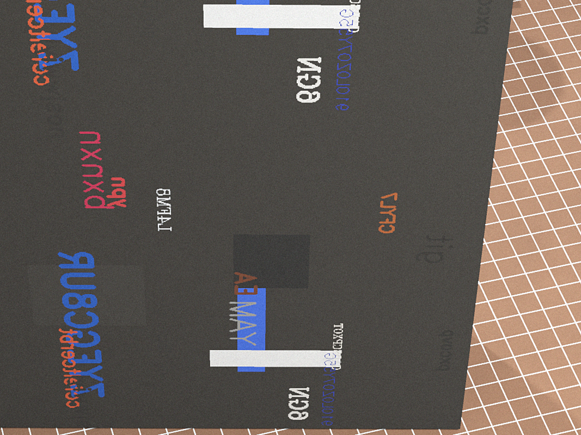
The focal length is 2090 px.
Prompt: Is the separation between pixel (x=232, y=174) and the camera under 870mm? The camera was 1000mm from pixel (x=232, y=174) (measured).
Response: No.

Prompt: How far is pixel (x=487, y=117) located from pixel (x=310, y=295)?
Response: A string stretched from pixel (x=487, y=117) to pixel (x=310, y=295) would measure 150mm.

